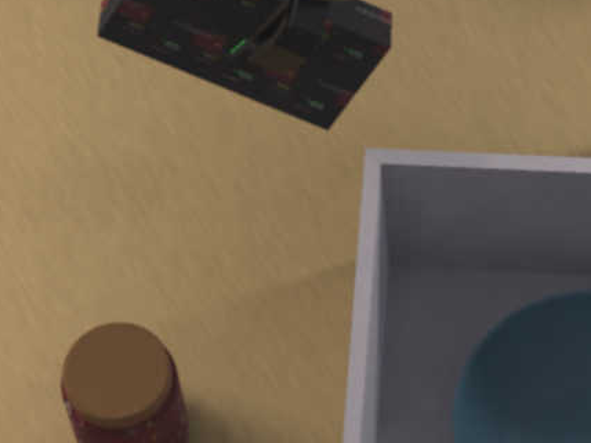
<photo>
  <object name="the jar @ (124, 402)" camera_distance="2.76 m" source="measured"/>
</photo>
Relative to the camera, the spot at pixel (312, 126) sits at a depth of 3.02 m.
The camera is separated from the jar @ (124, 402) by 2.76 m.
